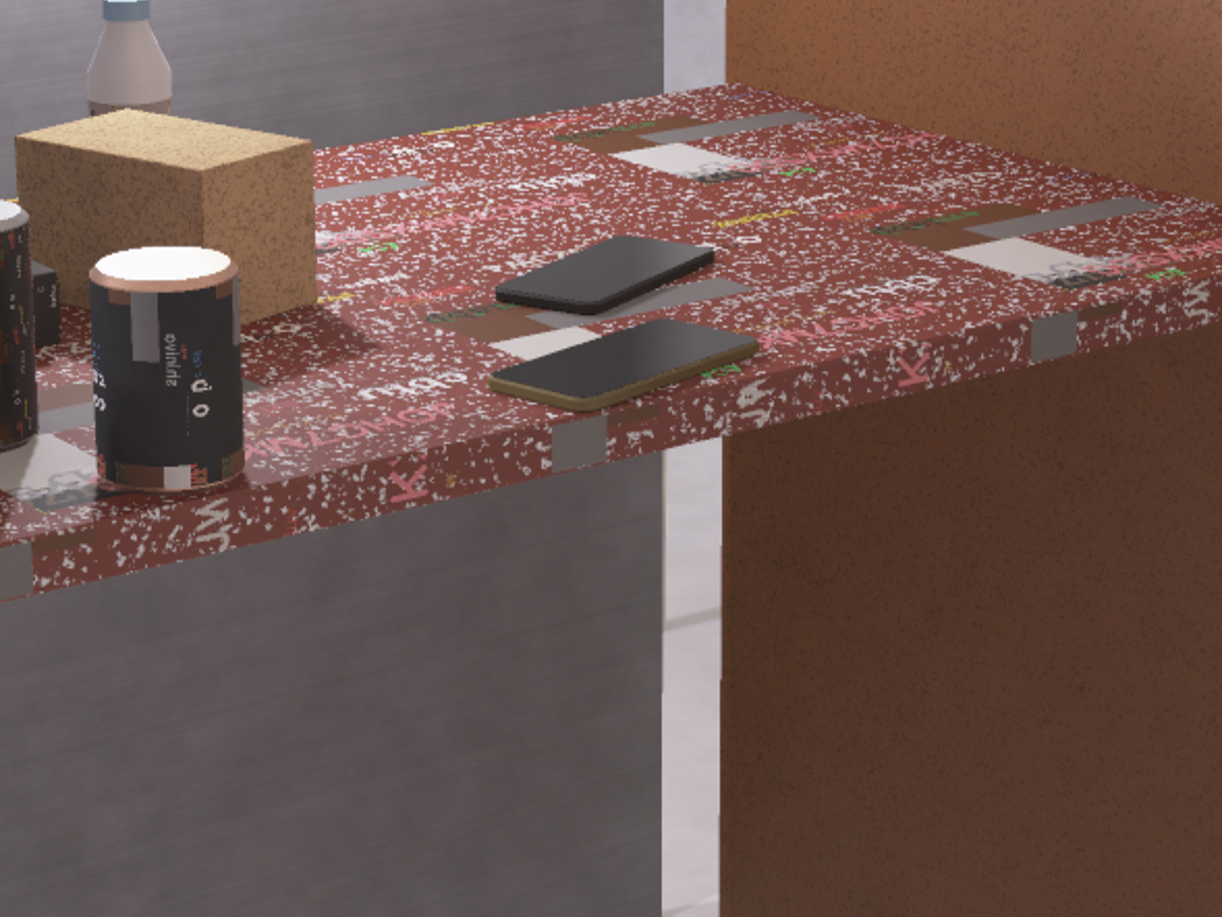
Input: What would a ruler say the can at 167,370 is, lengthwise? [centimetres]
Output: I'd put the can at 167,370 at 12 centimeters.
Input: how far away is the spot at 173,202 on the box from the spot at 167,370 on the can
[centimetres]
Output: Looks like 30 centimeters.
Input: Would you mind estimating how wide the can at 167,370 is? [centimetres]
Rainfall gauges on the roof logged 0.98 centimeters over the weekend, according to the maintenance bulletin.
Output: 7 centimeters wide.
